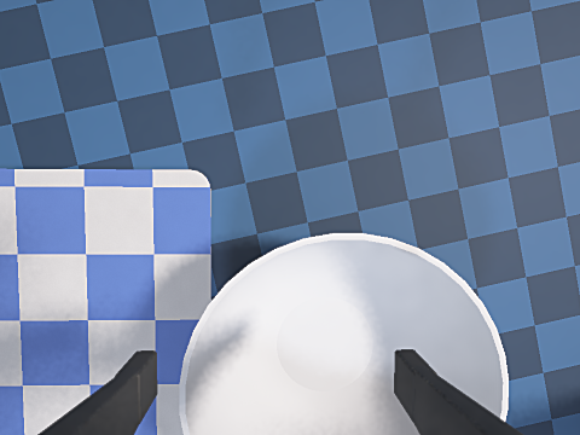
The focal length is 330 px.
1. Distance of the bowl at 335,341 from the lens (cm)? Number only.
22.5
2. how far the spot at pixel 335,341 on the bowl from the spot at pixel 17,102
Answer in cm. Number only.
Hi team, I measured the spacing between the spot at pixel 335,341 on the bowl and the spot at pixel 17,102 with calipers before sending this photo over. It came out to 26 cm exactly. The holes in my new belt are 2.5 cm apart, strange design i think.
26
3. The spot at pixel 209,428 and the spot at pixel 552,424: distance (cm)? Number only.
24.1
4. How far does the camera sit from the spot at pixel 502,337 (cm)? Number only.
23.7
